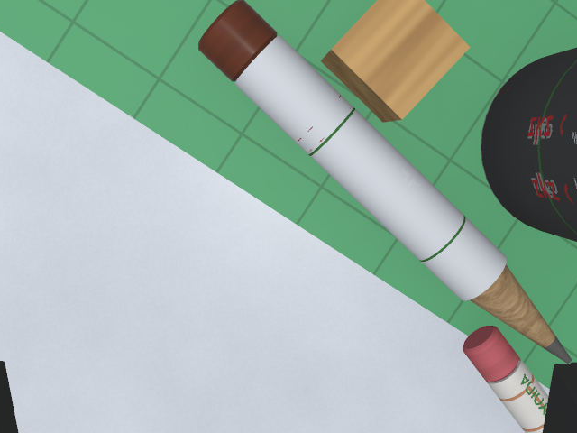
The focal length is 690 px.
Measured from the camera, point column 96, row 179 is 198 millimeters away.
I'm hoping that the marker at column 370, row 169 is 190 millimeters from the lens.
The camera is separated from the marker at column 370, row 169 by 184 millimeters.
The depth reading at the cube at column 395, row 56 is 174 millimeters.
